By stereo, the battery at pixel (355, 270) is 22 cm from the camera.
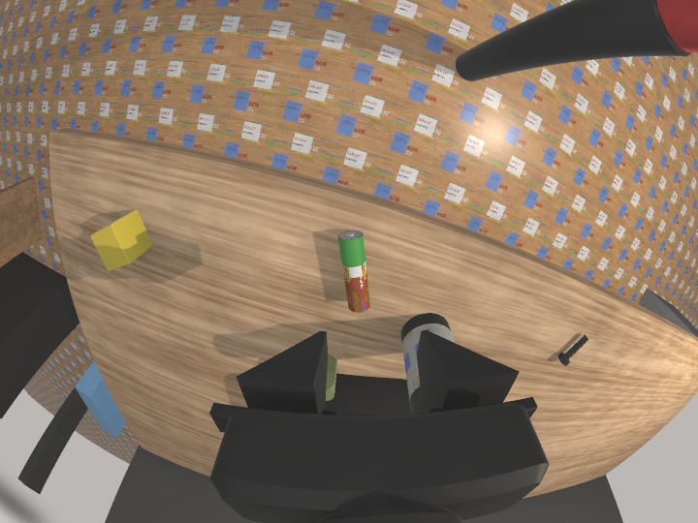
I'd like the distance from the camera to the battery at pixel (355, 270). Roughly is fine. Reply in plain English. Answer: The camera sees the battery at pixel (355, 270) at a depth of 22 cm.
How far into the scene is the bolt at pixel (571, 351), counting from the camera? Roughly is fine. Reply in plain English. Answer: Seen from the camera, the bolt at pixel (571, 351) lies at a depth of 27 cm.
